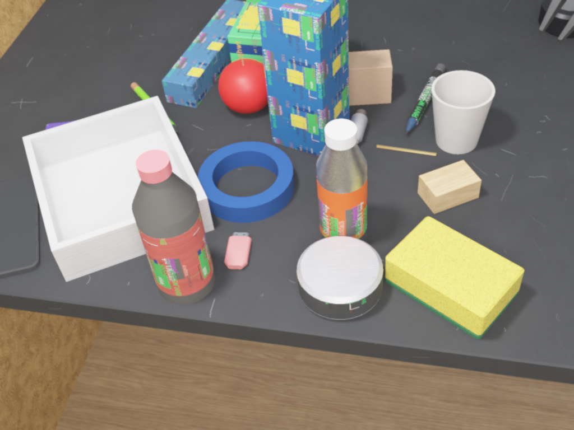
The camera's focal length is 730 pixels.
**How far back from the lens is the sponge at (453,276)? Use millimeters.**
around 697 millimetres

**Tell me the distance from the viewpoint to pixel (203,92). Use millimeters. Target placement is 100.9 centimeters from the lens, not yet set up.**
around 970 millimetres

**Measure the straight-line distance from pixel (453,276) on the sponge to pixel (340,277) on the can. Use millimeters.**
around 108 millimetres

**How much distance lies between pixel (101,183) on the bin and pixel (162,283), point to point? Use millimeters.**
around 205 millimetres

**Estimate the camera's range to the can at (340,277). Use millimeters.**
around 711 millimetres

